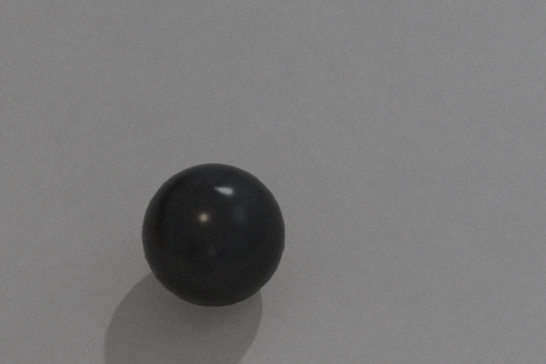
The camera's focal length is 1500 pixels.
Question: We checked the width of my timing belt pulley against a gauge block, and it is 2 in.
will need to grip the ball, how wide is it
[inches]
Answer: Something like 1.5 in.

